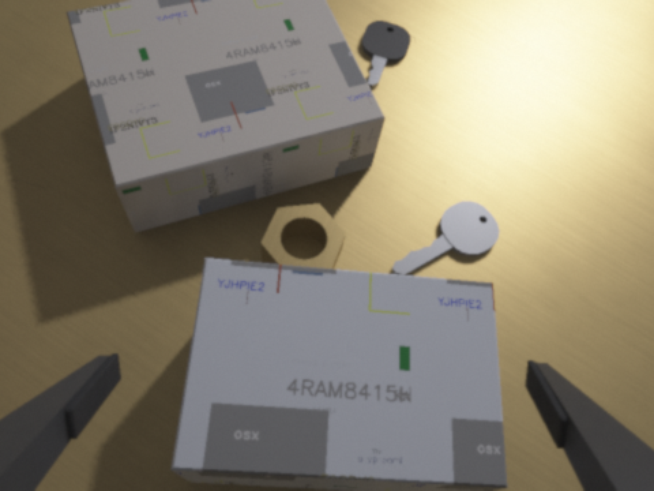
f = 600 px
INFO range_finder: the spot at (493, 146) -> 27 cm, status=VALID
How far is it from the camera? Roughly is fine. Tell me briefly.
The range from the camera to the spot at (493, 146) is 27 cm.
